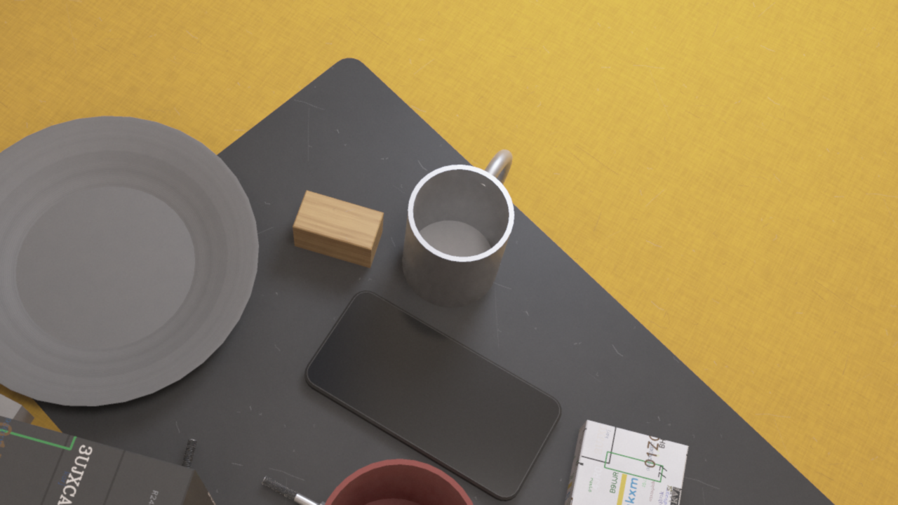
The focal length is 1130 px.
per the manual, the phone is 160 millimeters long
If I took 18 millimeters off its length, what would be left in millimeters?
142
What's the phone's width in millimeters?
77
